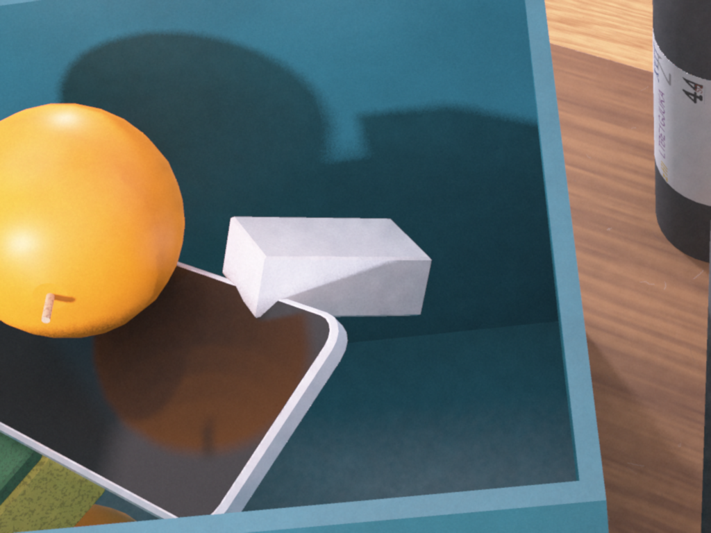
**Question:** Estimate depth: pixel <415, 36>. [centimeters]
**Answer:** 52.5cm

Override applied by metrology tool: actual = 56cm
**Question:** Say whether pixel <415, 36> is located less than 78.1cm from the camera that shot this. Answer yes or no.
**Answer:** Yes

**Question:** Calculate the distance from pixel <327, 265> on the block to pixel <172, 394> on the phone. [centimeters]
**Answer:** 6.5cm

